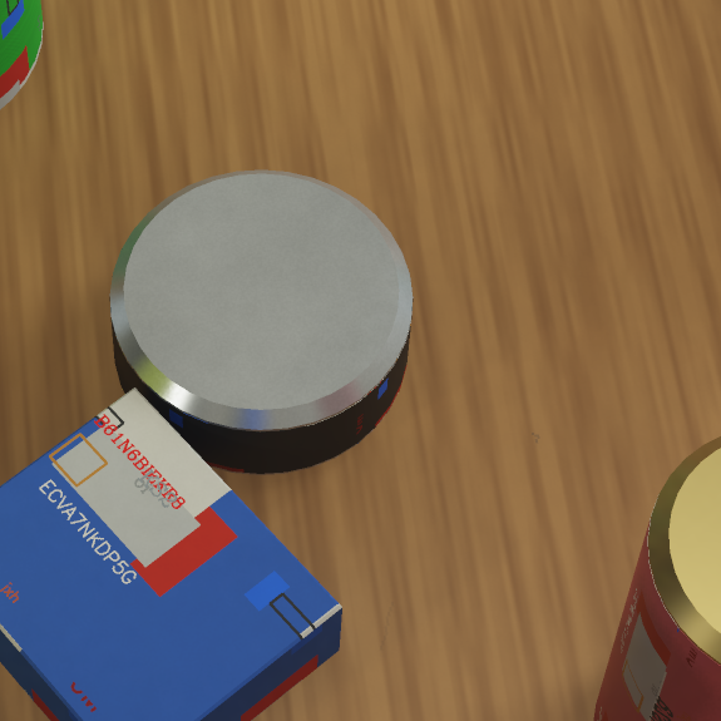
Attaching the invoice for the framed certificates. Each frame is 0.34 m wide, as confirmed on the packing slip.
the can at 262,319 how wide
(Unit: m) About 0.083 m across.
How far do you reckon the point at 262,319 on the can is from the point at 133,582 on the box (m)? About 0.085 m.
